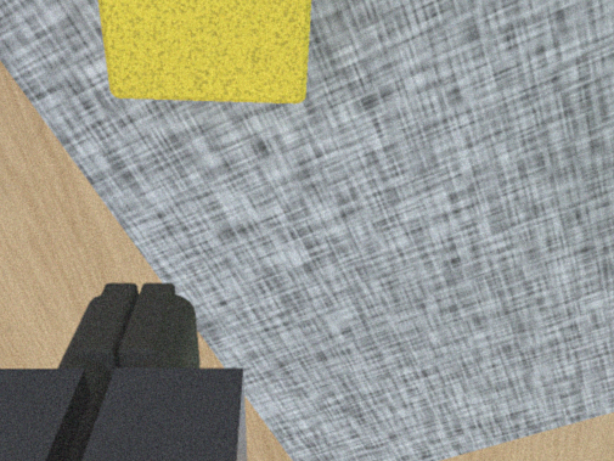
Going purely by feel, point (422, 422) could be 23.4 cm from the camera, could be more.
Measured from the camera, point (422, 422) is 33.8 cm away.
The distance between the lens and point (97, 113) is 21.9 cm.
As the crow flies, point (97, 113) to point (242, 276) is 10.5 cm.
